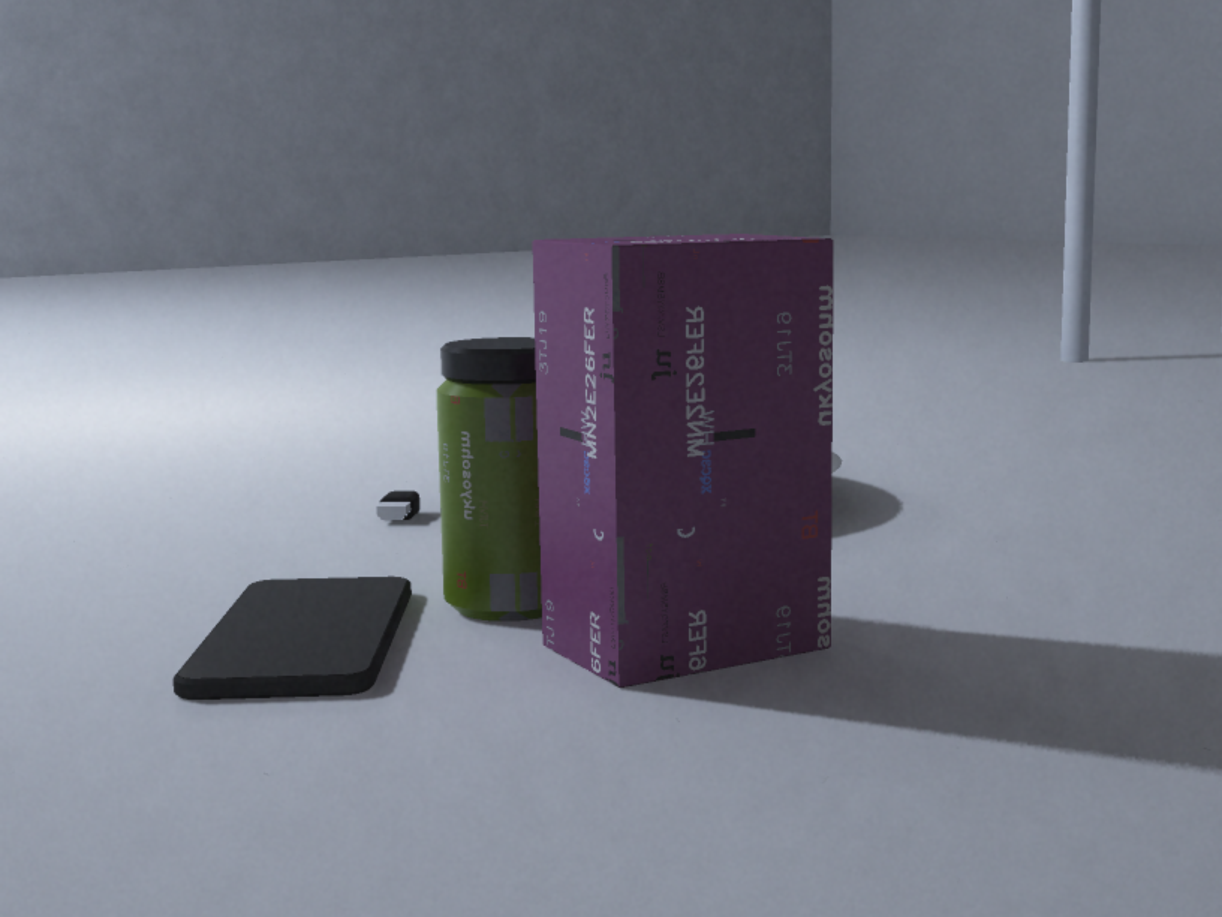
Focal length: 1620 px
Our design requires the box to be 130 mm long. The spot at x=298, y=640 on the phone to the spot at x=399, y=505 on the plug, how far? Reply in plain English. 257 mm or so.
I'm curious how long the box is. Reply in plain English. It's about 169 mm long.
